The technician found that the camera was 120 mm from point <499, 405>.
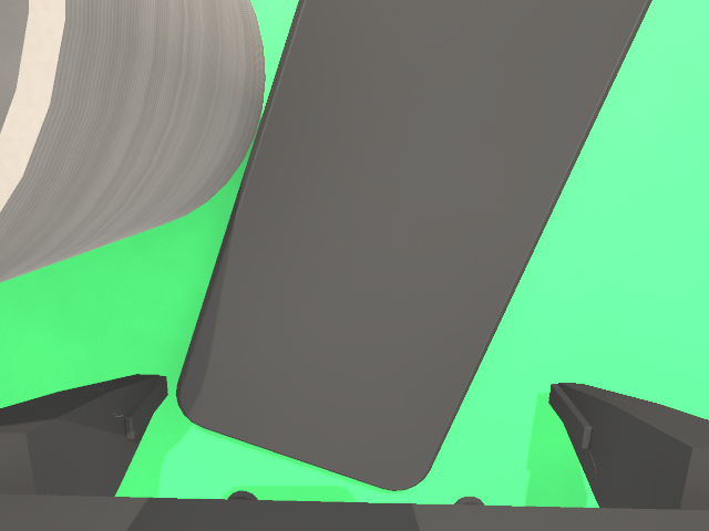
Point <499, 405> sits 120 mm from the camera.
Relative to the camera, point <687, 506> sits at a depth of 69 mm.
